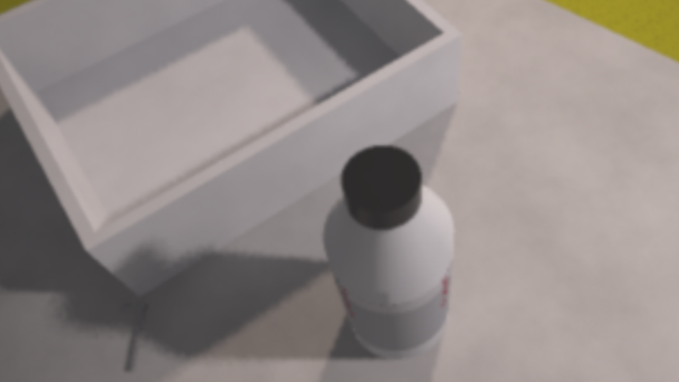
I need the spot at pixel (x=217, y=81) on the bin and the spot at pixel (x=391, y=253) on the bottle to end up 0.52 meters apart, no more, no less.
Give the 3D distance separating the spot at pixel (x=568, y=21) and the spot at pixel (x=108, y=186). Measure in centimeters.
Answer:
Estimated: 34.7 centimeters.
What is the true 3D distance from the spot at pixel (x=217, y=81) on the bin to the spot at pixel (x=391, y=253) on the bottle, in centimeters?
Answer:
26 centimeters
